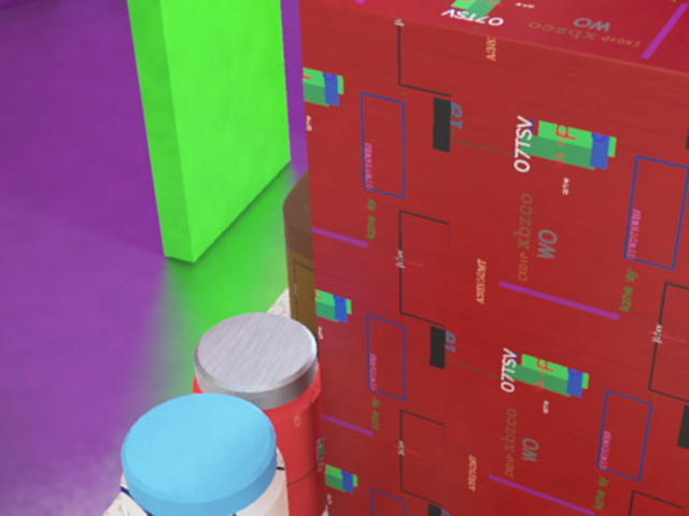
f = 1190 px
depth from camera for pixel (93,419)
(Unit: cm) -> 164 cm.
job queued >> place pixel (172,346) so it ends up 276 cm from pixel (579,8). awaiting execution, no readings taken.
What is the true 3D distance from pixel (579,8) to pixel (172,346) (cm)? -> 141.3 cm.
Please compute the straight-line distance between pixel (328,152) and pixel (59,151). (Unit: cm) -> 187.4 cm.
